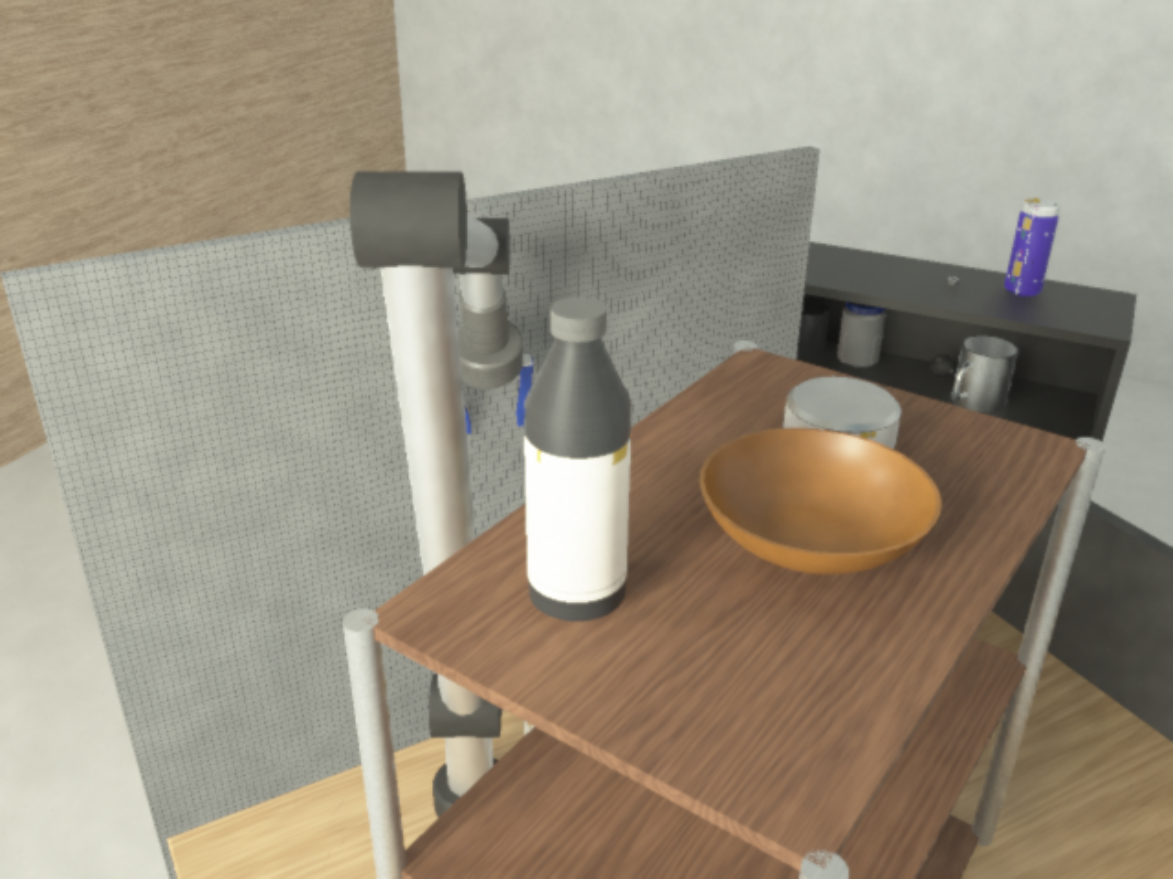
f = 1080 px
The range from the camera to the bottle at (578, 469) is 59.4 centimeters.
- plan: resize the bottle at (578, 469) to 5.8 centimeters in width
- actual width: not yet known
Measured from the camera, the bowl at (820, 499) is 75.7 centimeters away.
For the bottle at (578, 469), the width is 5.7 centimeters.
